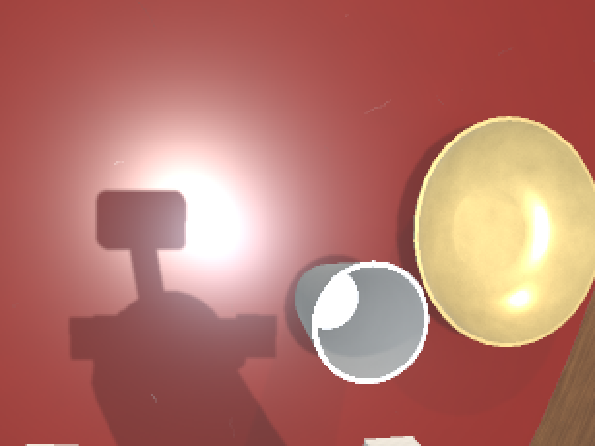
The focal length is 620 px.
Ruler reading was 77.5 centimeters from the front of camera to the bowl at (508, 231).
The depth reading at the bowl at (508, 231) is 77.5 centimeters.
